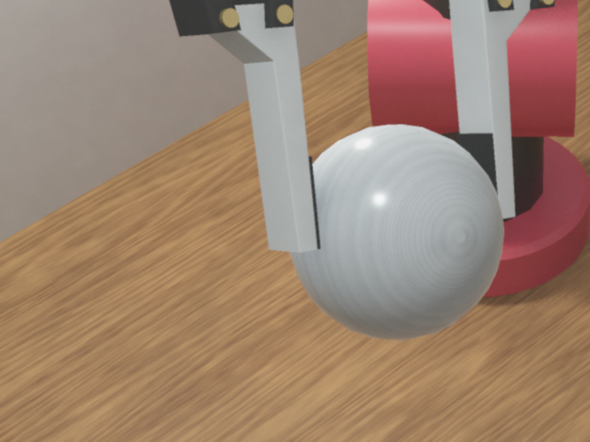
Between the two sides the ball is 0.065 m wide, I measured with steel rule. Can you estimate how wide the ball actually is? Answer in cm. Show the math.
Real size: about 6.5 cm (given)
No estimate is needed, so the answer is 6.5 cm.
